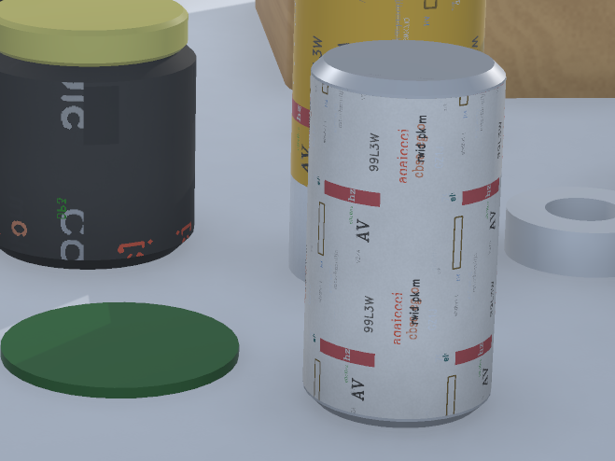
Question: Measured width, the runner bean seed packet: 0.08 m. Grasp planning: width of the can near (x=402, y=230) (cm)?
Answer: Somewhere near 6.5 centimeters.

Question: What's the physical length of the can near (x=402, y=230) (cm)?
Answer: Estimated 13.3 centimeters.

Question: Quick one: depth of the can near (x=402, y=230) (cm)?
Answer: Maybe 76.3 centimeters.

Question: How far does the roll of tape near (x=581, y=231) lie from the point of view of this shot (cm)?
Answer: Roughly 93.4 centimeters.

